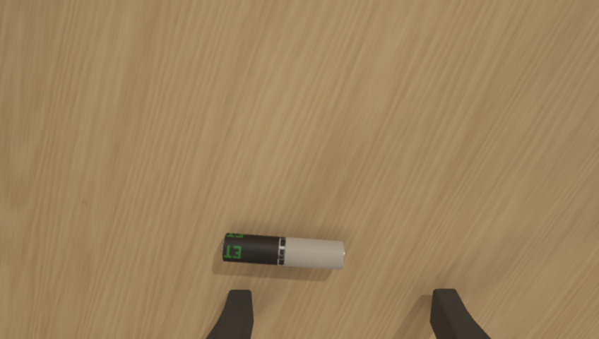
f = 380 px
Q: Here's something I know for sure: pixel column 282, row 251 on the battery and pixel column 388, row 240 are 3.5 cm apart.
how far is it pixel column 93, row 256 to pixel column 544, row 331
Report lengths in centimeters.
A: ~15.8 cm
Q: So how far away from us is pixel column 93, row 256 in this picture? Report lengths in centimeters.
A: ~12.5 cm
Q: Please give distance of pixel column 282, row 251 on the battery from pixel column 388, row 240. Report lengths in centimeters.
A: 3.5 cm
